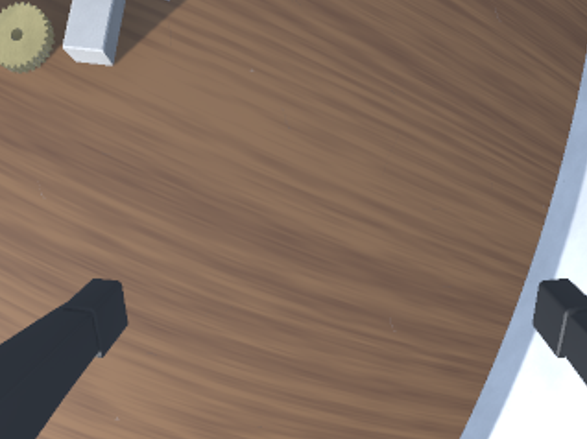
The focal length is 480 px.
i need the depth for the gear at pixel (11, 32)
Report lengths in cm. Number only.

27.1

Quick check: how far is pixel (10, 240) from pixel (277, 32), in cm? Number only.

24.4

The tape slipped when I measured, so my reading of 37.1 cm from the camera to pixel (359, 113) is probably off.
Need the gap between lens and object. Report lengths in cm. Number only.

34.5

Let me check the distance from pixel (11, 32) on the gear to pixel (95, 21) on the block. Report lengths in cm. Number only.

7

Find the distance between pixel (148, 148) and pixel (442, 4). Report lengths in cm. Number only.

25.6

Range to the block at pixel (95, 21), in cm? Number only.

26.2

